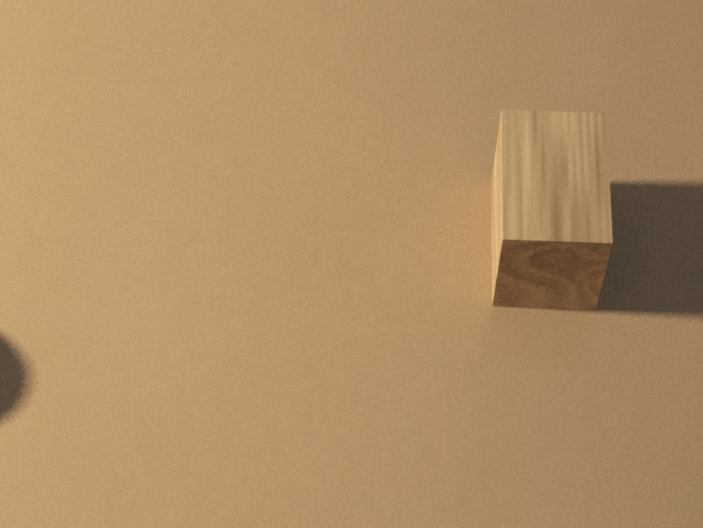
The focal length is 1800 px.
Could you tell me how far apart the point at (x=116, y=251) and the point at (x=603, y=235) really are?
Roughly 143 mm.
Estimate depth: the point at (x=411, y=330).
I'd estimate 514 mm.
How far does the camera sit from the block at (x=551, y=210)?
492 mm from the camera.
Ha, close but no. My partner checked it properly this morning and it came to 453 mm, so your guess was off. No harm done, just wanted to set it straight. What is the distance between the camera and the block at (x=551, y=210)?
The stated value is 453 mm.
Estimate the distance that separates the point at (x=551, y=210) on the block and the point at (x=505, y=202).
12 mm
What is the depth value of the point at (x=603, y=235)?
Depth: 449 mm.
